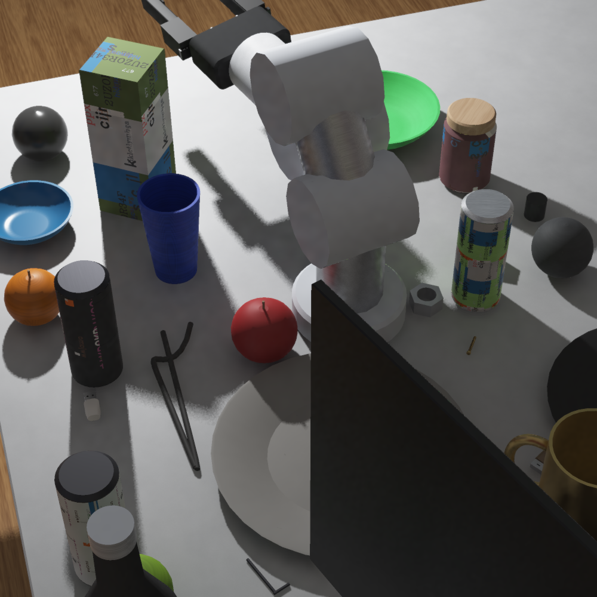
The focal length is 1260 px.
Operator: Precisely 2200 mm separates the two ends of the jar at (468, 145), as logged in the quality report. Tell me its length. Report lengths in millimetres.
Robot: Roughly 111 mm. The 2200 mm figure must have the wrong number or unit.
